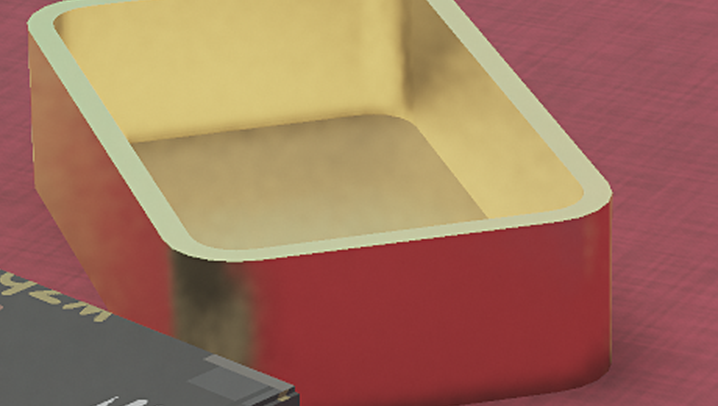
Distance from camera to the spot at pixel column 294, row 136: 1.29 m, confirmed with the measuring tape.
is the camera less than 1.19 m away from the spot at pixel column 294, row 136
No.

